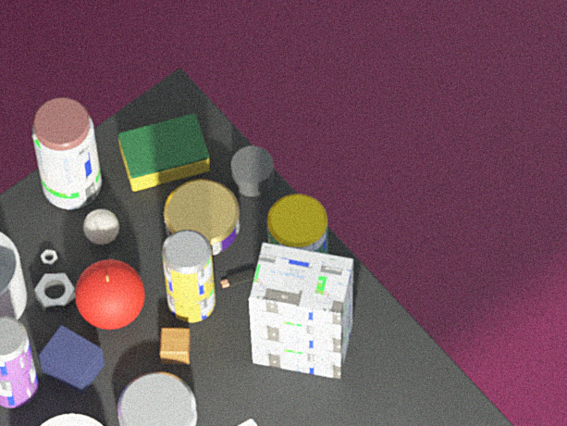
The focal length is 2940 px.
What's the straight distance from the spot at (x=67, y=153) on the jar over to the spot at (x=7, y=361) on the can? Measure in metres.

A string stretched from the spot at (x=67, y=153) on the jar to the spot at (x=7, y=361) on the can would measure 0.25m.

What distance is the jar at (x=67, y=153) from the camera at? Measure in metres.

The jar at (x=67, y=153) is at a depth of 3.26m.

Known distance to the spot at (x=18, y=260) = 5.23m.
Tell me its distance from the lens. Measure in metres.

Seen from the camera, the spot at (x=18, y=260) lies at a depth of 5.23m.

